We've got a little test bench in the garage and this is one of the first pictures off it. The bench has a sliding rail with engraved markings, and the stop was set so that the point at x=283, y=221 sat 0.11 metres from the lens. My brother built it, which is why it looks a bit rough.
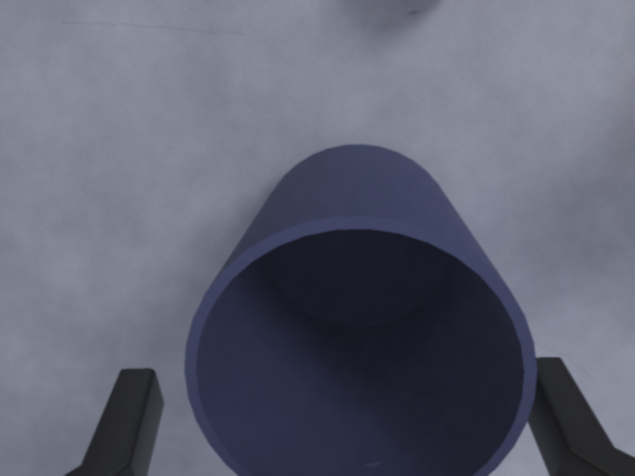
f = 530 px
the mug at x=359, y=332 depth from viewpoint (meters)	0.205
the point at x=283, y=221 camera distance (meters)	0.11
